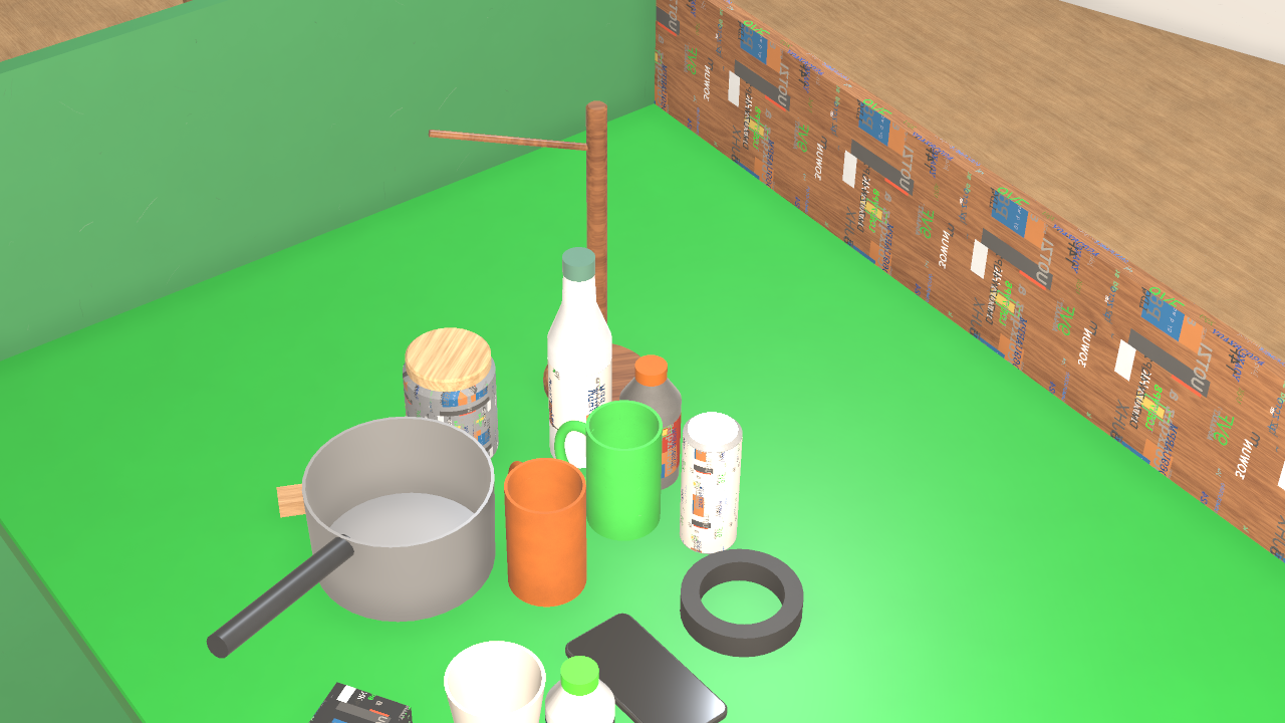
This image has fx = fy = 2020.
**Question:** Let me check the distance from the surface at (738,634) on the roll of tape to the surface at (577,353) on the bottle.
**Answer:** approximately 1 ft

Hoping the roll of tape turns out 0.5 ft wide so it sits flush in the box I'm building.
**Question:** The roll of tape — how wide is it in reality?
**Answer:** approximately 0.4 ft

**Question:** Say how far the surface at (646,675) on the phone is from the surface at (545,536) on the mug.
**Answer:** approximately 0.5 ft

